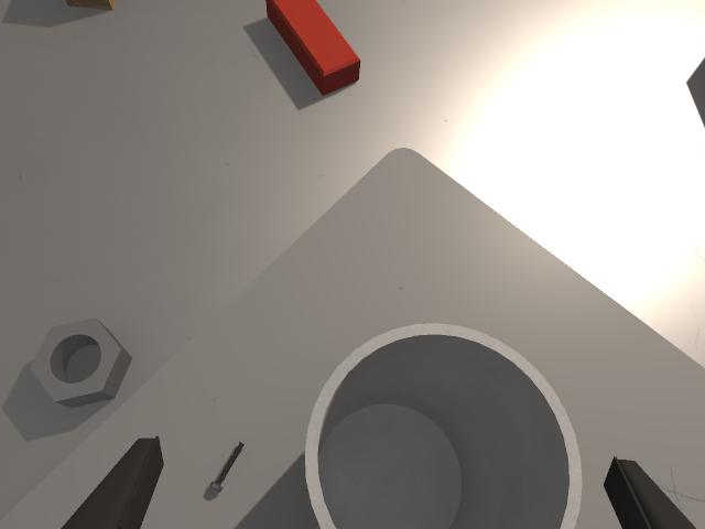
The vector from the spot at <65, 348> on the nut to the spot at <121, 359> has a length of 2.6 centimetres.
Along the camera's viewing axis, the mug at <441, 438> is 24.2 centimetres out.
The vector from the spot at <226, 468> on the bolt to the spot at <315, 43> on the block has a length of 21.8 centimetres.
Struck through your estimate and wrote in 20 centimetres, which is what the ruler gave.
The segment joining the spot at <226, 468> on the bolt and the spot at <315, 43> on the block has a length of 20 centimetres.
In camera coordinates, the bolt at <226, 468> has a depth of 21.3 centimetres.
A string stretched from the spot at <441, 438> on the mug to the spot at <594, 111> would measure 18.6 centimetres.
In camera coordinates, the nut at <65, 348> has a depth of 22.3 centimetres.
